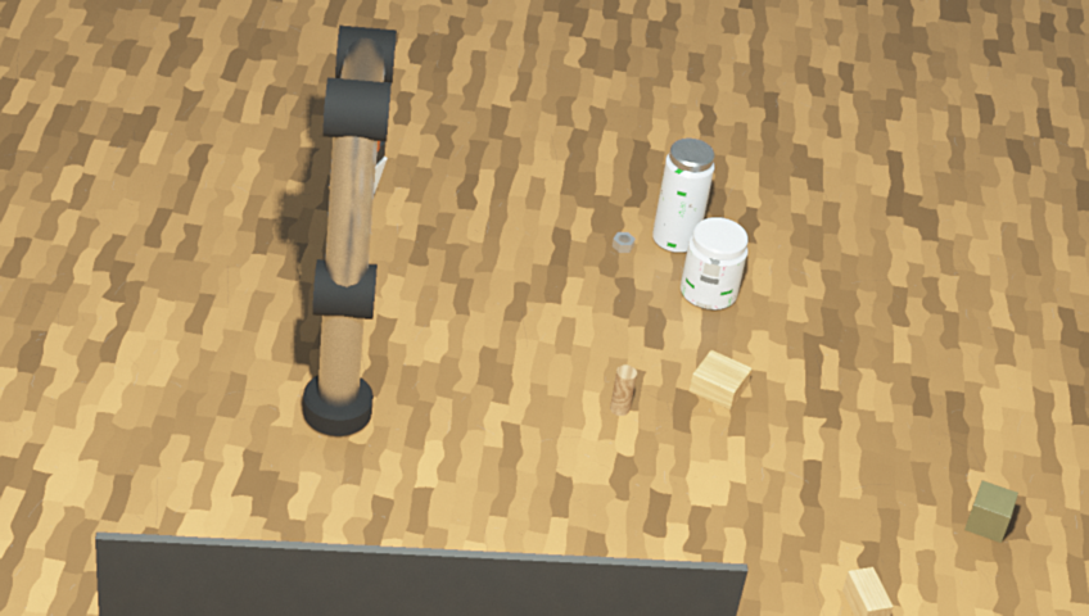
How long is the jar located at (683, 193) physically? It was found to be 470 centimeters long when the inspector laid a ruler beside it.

That 470 centimeters doesn't fit this picture. I'd estimate 16 centimeters.

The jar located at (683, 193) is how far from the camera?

280 centimeters.

